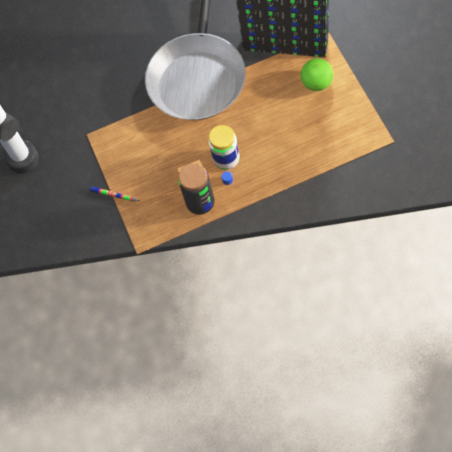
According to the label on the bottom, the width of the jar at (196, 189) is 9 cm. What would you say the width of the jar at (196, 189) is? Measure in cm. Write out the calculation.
True size ~ 9.0 cm (as stated)
Answer: 9.0 cm
